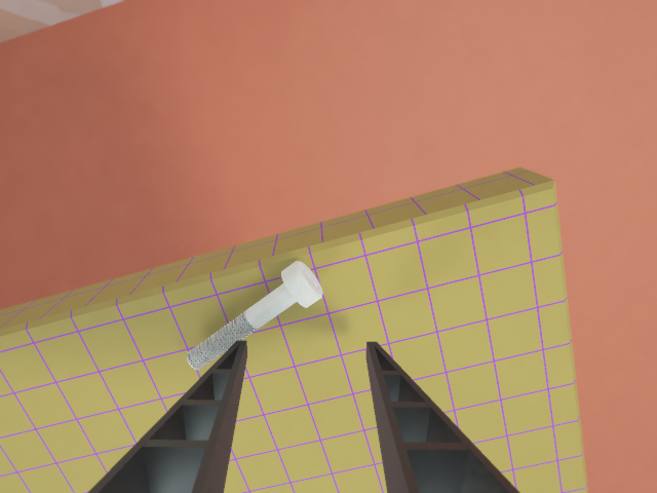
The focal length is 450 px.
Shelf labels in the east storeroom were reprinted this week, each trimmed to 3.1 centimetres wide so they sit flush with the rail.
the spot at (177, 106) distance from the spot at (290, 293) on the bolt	70 centimetres
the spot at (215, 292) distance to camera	16 centimetres
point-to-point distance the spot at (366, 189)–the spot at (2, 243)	69 centimetres
